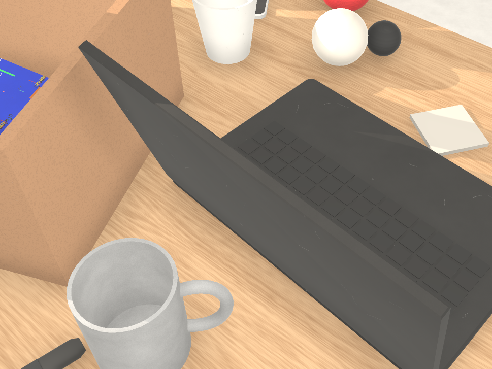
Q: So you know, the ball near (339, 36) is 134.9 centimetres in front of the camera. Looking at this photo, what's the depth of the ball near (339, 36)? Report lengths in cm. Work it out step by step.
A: Depth ~ 134.9 cm (your figure)
No estimate is needed, so the answer is 134.9 cm.
